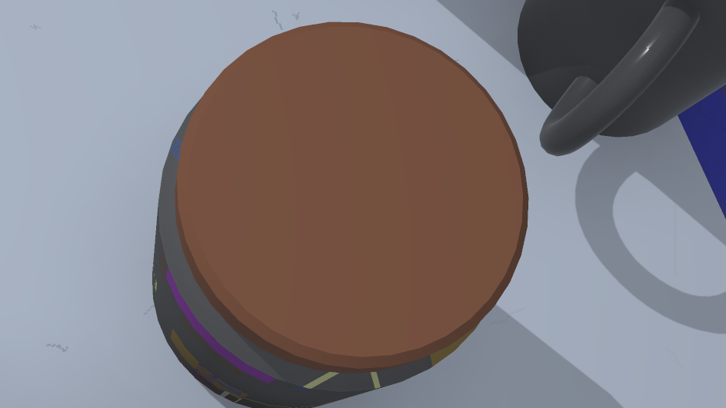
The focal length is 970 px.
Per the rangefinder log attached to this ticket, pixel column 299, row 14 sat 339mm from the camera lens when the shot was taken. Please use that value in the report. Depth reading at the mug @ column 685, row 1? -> 268mm.
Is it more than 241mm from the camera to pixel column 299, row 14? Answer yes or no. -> yes
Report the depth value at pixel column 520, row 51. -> 354mm.
